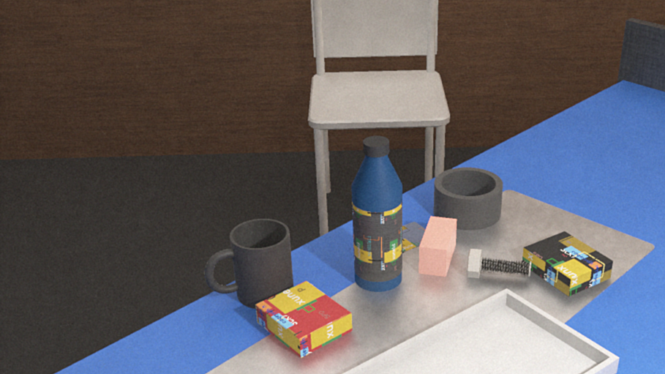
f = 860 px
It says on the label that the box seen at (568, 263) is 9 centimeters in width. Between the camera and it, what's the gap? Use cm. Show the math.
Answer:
Real span = 9.0 cm (as stated)
Endpoints: (533, 243), (598, 282)
Span in pixels = sqrt((598 - 533)^2 + (282 - 243)^2) = 76 px
Depth = focal length * real span / span in pixels = 860 * 9.0 / 76 = 101.8 cm
